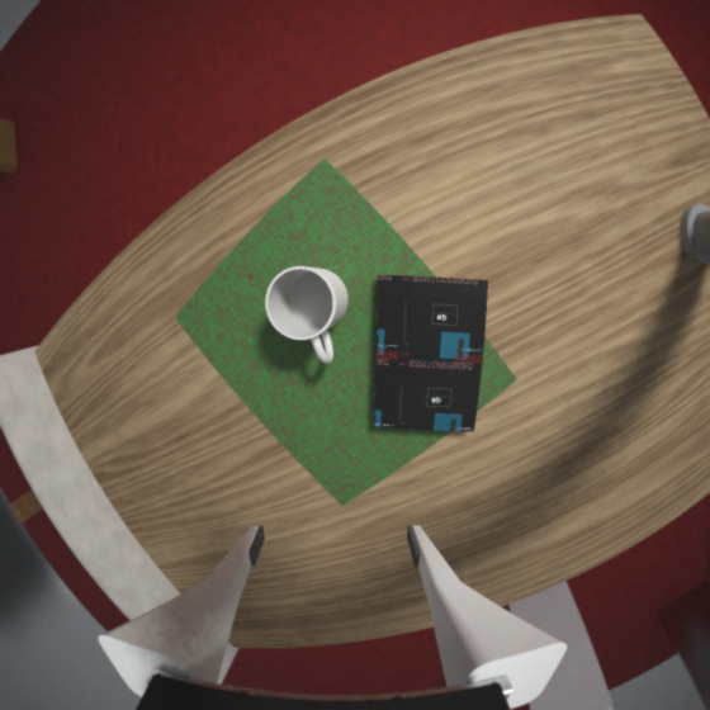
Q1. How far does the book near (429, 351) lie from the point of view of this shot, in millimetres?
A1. ~414 millimetres

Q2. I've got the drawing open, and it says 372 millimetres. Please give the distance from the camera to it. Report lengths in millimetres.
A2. 372 millimetres

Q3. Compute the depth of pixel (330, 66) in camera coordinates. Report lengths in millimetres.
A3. ~1036 millimetres

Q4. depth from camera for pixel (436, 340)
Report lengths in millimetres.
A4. ~368 millimetres

